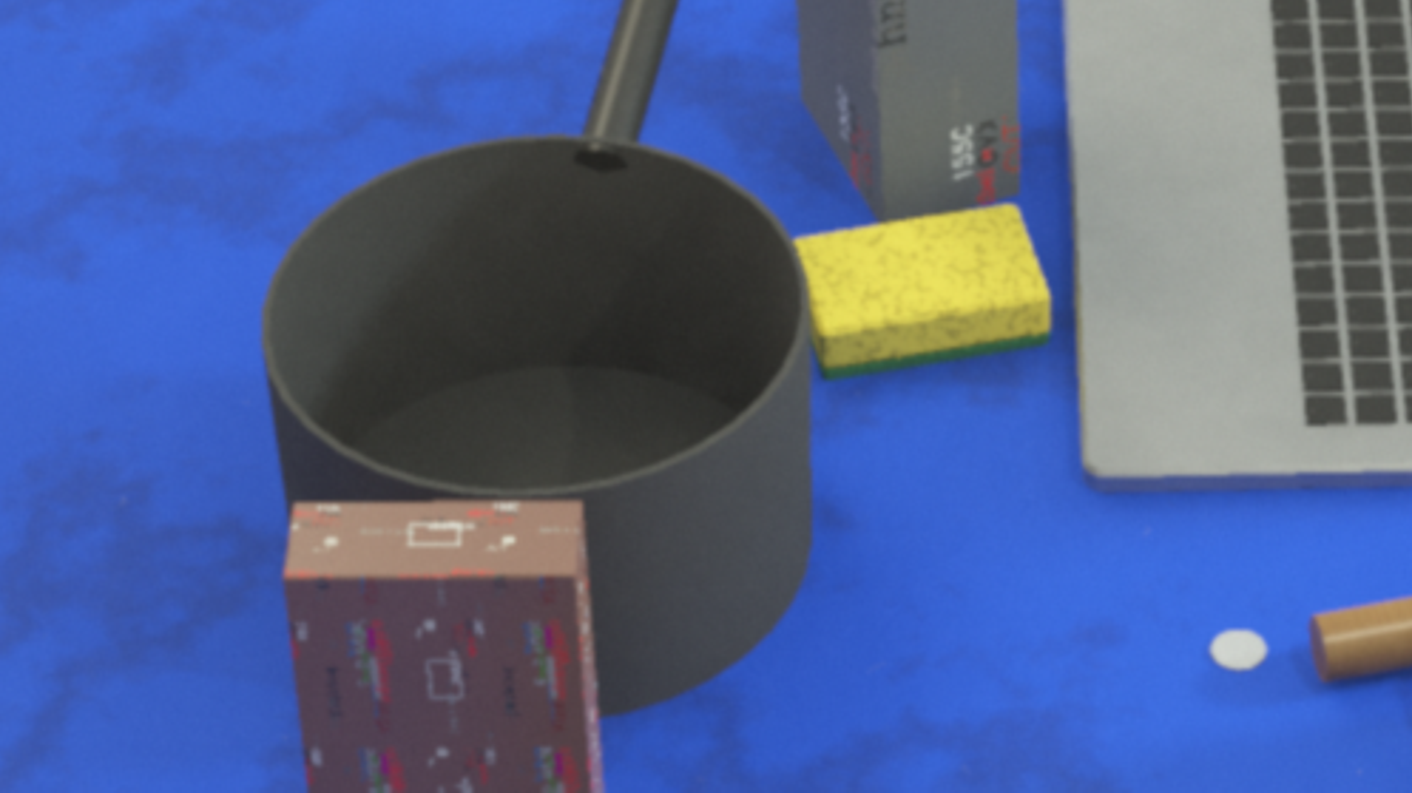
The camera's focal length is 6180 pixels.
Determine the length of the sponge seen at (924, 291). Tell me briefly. close to 9 centimeters
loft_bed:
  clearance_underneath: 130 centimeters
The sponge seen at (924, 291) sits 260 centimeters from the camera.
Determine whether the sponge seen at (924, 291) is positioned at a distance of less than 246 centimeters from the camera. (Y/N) N.
